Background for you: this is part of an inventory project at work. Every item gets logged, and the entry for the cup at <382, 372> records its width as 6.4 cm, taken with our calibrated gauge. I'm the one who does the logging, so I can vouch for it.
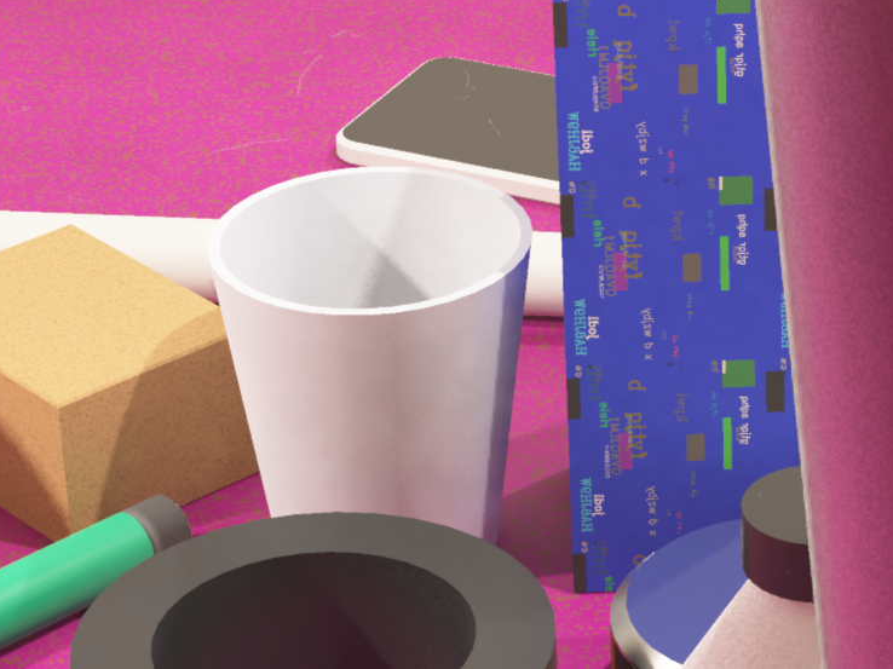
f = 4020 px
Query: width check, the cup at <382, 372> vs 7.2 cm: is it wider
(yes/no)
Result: No
